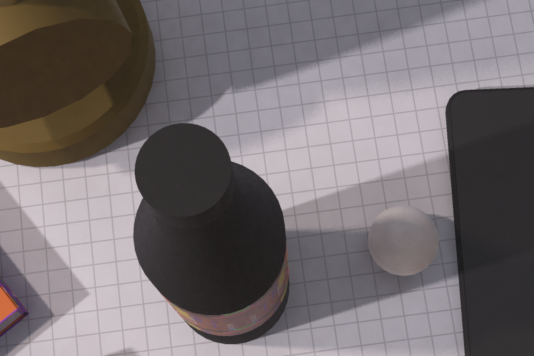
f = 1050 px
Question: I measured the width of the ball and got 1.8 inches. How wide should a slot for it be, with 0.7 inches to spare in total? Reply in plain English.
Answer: That comes to 2.5 inches.

